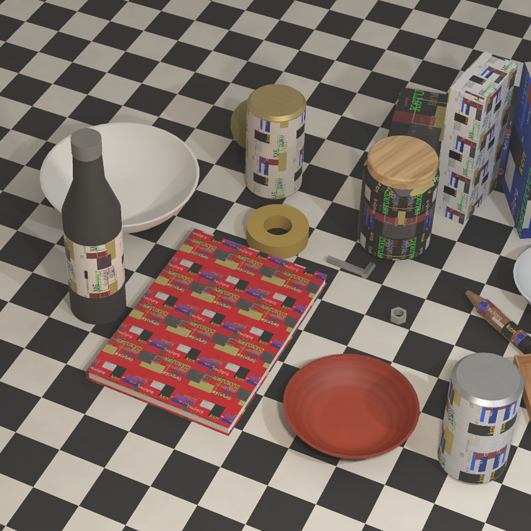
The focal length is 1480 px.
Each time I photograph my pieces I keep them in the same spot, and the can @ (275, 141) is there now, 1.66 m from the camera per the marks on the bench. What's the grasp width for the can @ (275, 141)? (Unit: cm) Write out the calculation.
Depth = 166.0 cm (your figure)
Opposite edges: (246, 140), (303, 142)
Apparent span = √((303 - 246)² + (142 - 140)²) = 57 px
Physical span = depth · apparent span / focal length = 166.0 · 57 / 1480 = 6.4 cm
